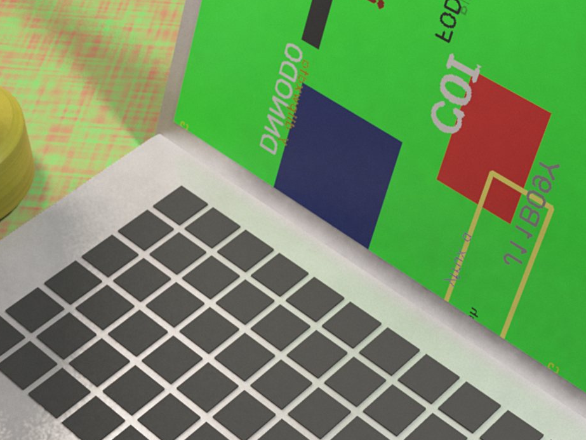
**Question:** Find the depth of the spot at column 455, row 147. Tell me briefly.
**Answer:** 505 millimeters or so.

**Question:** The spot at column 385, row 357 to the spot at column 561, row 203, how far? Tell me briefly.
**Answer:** I get 88 millimeters.

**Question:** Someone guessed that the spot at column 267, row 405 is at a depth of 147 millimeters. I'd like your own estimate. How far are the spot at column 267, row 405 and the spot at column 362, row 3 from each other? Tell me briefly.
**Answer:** Roughly 152 millimeters in a straight line.

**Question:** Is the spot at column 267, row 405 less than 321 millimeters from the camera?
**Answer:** no

